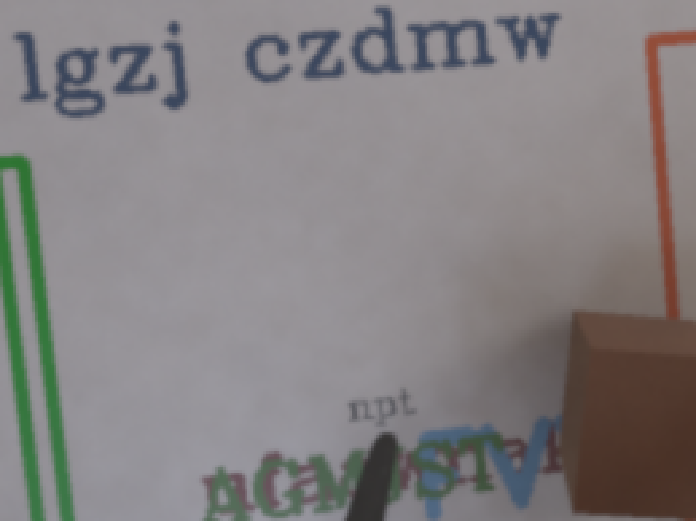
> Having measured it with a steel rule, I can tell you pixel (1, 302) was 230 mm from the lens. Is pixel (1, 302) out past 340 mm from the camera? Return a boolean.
False
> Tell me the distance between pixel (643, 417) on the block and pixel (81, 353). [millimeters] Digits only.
118
